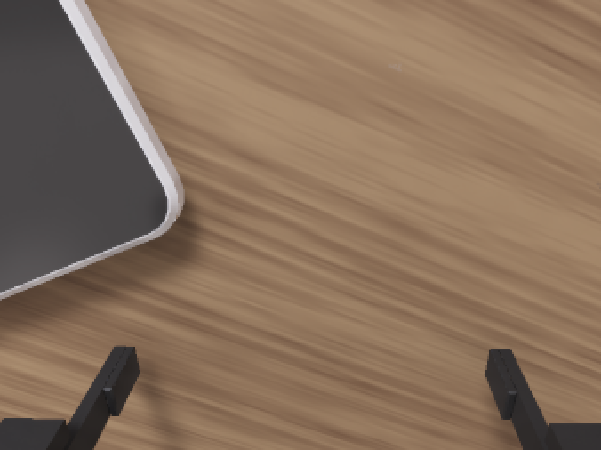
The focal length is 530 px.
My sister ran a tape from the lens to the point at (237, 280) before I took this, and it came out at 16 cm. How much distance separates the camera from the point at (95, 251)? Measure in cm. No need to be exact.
About 15 cm
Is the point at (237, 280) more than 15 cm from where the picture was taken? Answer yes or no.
Yes
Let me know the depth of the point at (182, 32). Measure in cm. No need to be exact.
About 14 cm
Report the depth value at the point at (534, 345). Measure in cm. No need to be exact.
About 16 cm
